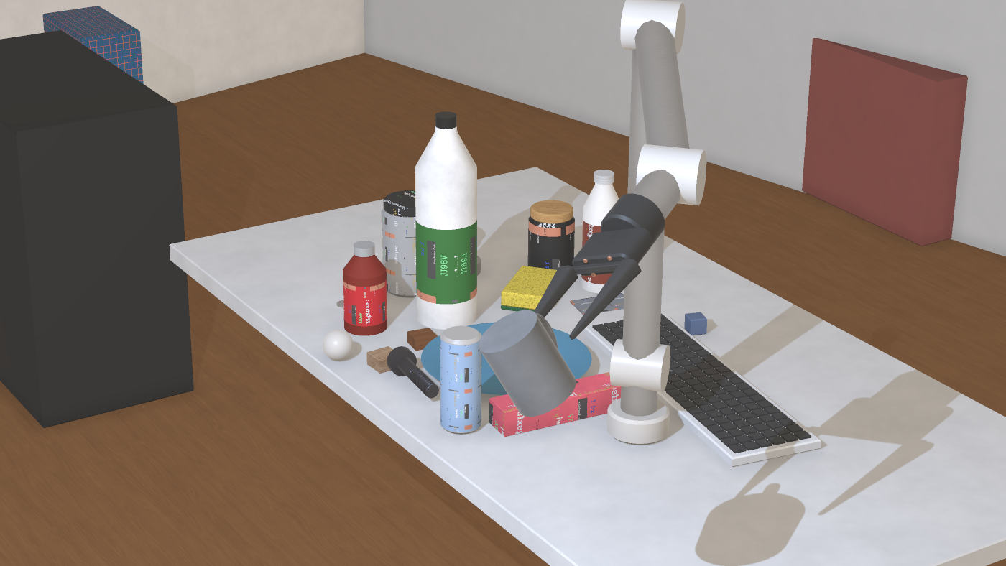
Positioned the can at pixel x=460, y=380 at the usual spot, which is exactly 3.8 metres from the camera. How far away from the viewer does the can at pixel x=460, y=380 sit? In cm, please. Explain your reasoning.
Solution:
Distance from the camera = 380.0 cm (your figure)
There's nothing to calculate: the depth is 380.0 cm.
